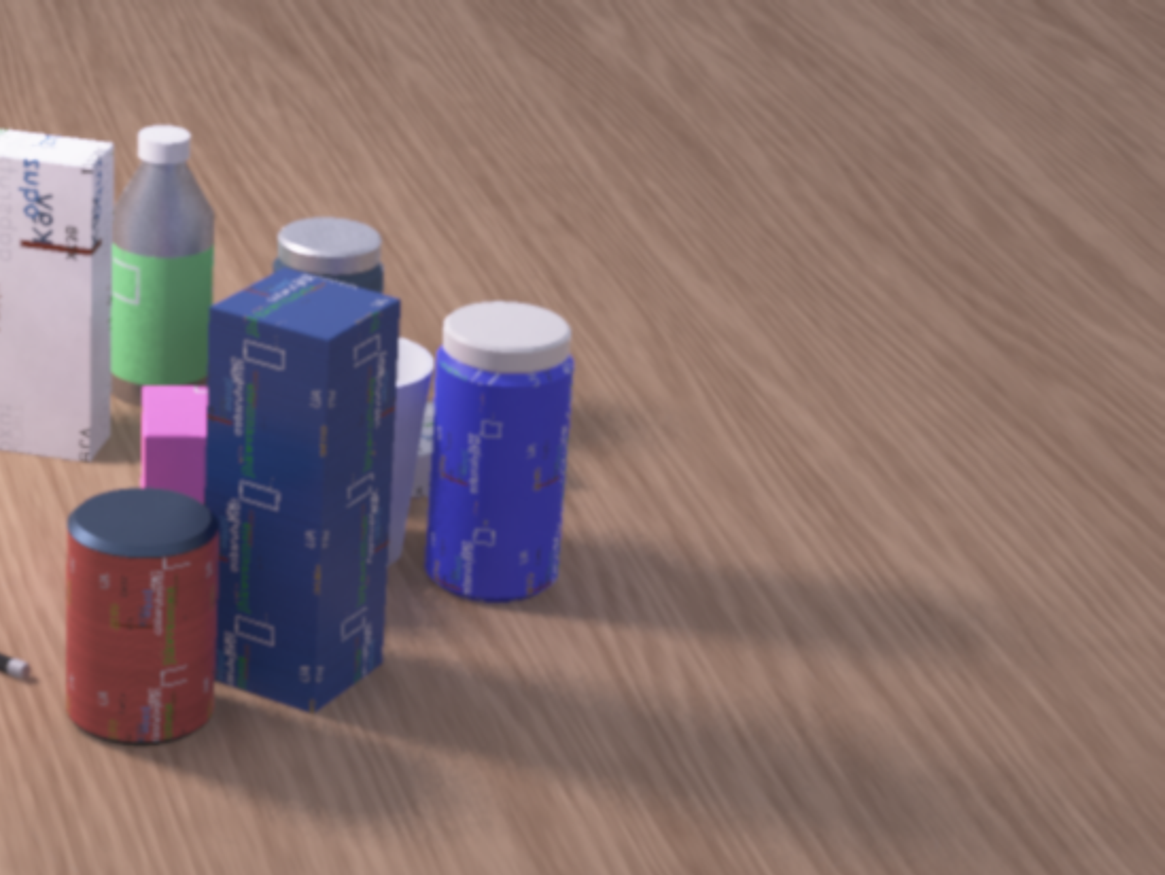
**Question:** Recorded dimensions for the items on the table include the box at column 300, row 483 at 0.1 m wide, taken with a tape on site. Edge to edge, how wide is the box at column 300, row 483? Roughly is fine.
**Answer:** 0.1 m

